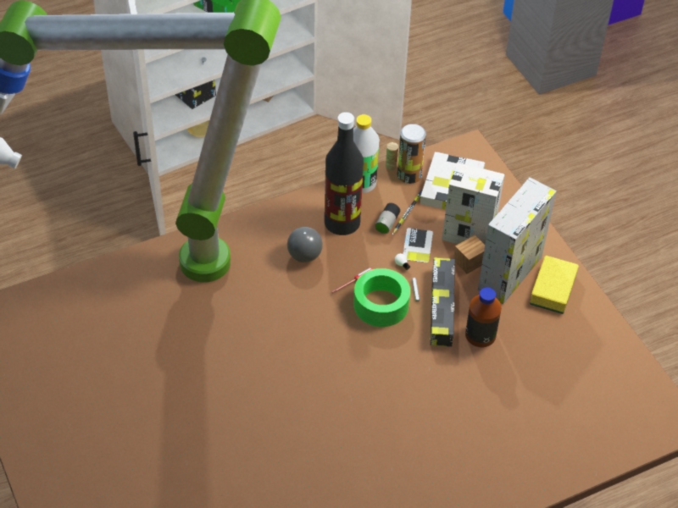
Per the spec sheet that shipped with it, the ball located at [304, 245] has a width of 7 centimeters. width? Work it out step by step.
Actual size ≈ 7.0 cm (from the question)
Answer: 7.0 cm
